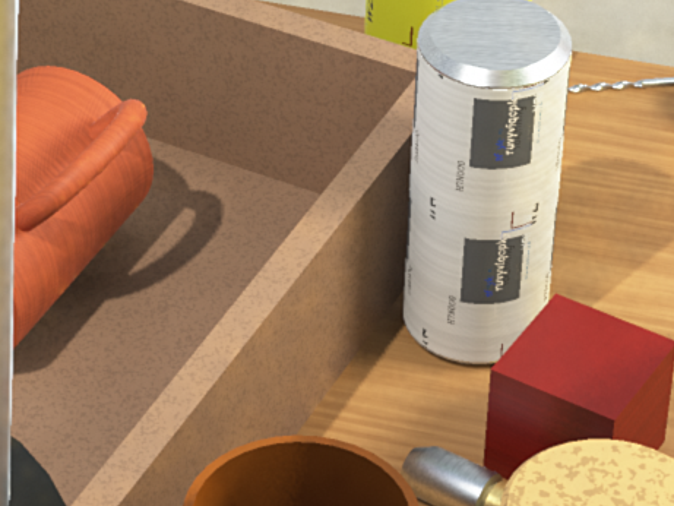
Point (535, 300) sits 112 centimeters from the camera.
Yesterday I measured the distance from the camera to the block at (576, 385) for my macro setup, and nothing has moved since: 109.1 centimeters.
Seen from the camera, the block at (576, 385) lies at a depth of 109.1 centimeters.
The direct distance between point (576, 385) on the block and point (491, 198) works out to 7.6 centimeters.
